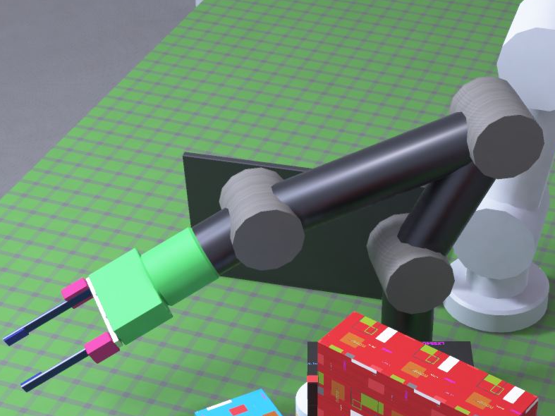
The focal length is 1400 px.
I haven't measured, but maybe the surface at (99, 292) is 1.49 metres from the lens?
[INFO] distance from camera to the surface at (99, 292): 1.53 metres
